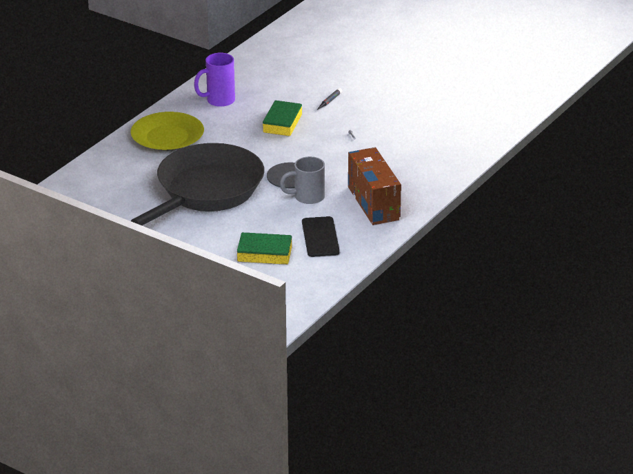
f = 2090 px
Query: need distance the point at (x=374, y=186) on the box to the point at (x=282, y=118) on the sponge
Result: 0.45 m.
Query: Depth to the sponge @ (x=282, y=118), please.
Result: 4.88 m.
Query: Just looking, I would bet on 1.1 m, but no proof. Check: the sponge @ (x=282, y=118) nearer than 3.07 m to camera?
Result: No.
